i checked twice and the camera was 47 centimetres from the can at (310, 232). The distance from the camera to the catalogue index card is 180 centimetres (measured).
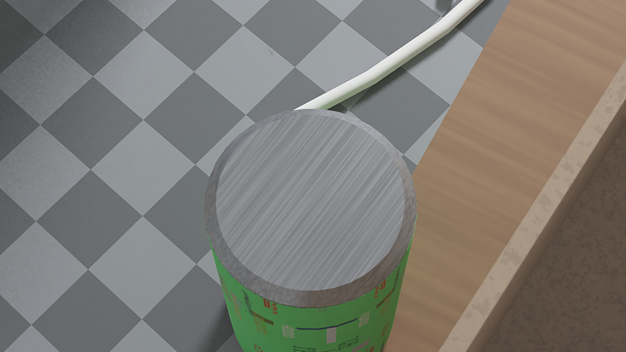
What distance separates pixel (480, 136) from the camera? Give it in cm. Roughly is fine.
67 centimetres

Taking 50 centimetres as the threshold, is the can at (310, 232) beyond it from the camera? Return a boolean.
false

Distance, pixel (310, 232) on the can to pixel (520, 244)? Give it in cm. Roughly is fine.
15 centimetres

